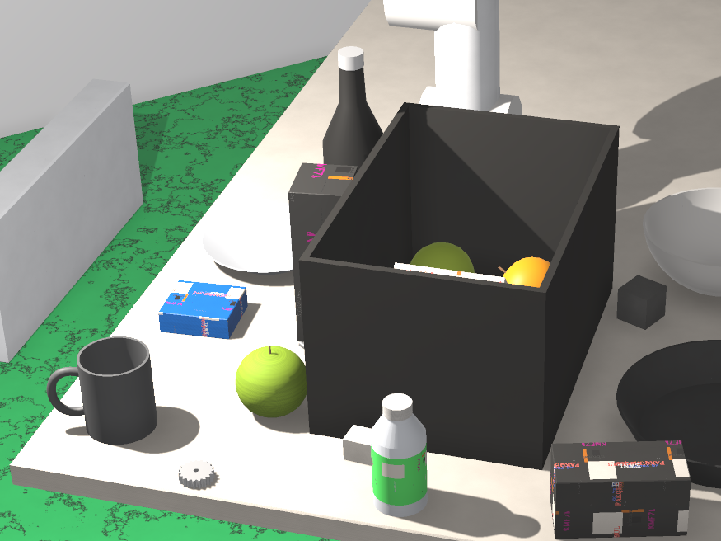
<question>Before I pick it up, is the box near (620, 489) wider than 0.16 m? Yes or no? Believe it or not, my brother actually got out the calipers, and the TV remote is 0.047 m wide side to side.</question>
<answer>no</answer>
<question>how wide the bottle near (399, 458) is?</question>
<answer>about 0.05 m</answer>
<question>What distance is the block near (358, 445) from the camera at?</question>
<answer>about 1.99 m</answer>
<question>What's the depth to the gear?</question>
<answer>about 1.97 m</answer>
